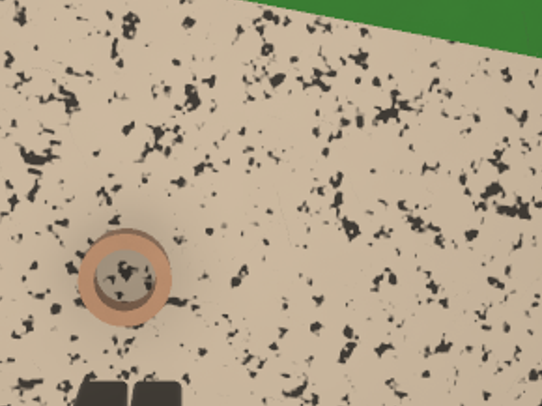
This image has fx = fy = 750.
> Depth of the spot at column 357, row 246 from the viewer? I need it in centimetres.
about 41.9 cm
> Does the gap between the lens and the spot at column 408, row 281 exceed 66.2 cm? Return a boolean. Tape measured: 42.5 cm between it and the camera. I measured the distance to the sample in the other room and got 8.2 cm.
false
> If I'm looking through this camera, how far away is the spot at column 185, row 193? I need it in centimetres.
about 40 cm
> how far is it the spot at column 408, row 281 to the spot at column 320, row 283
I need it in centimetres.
about 4.9 cm
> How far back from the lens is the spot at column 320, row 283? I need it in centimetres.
about 41.7 cm
